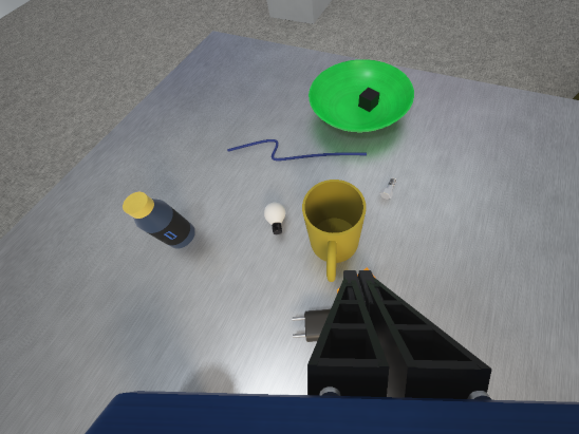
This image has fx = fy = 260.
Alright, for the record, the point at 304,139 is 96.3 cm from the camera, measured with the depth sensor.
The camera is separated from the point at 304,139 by 96.3 cm.
